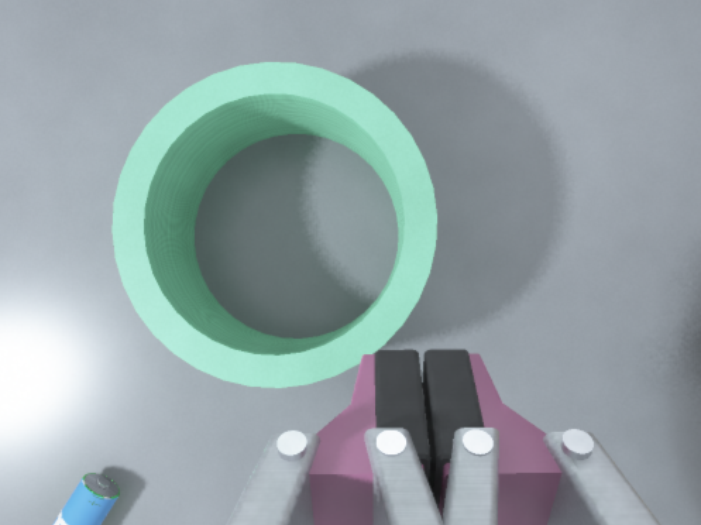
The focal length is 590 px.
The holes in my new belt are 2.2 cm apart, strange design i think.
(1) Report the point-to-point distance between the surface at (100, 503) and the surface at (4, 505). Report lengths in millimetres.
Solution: 44 mm
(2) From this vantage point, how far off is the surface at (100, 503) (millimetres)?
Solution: 207 mm
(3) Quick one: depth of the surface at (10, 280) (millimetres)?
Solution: 224 mm
